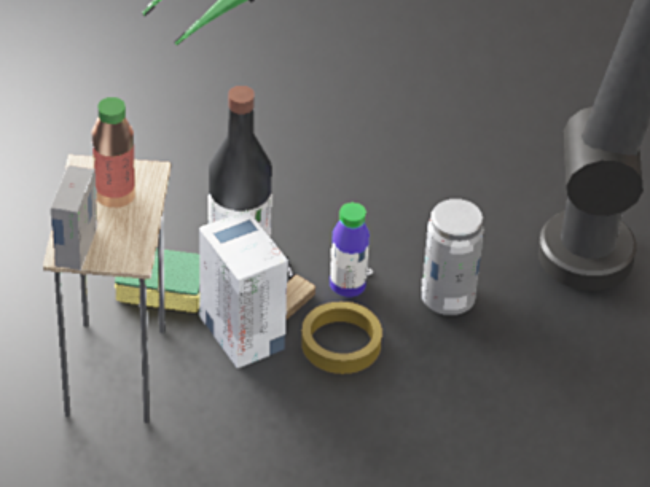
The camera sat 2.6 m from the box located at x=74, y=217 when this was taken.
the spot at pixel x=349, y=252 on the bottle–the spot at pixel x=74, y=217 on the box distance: 0.55 m.
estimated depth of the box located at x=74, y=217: 2.6 m.
